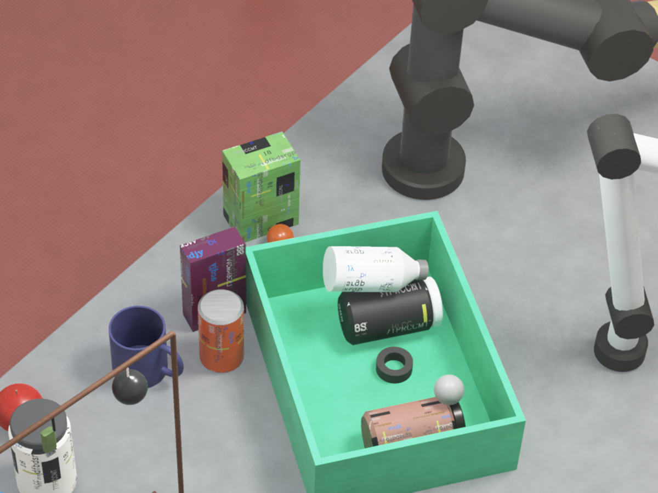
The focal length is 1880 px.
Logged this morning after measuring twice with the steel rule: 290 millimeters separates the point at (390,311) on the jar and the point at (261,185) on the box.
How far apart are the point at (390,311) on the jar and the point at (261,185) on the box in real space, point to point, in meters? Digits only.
0.29
